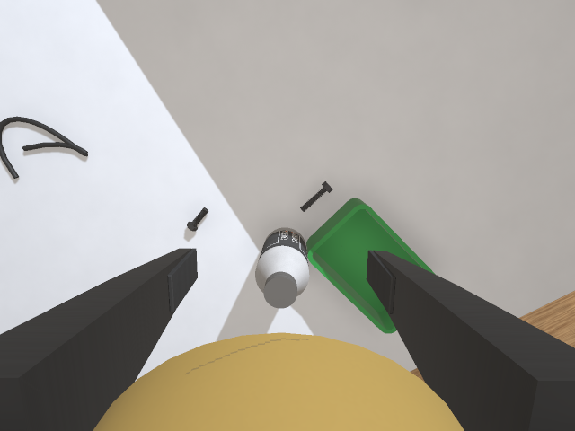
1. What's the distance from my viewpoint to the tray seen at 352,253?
about 409 millimetres
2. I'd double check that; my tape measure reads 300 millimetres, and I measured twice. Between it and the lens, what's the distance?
300 millimetres
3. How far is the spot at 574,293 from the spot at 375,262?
about 1134 millimetres
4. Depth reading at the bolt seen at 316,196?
about 286 millimetres
